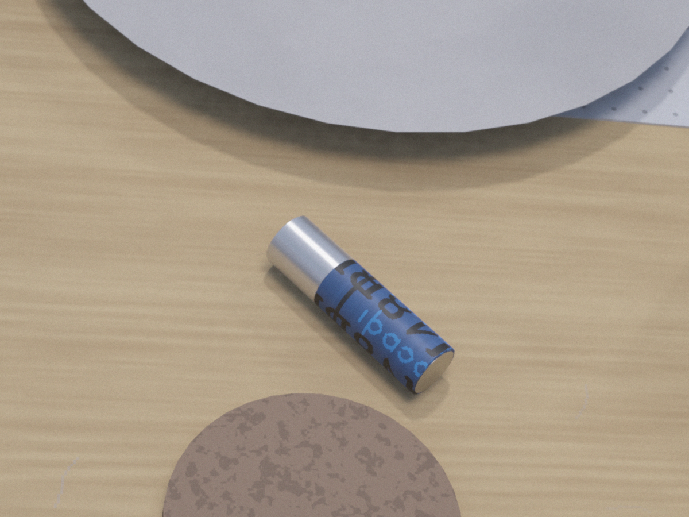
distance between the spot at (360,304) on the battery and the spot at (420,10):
14.6 centimetres.
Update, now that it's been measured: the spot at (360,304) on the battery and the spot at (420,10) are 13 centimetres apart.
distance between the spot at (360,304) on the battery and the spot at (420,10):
13 centimetres.
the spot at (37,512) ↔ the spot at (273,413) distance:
6.6 centimetres.
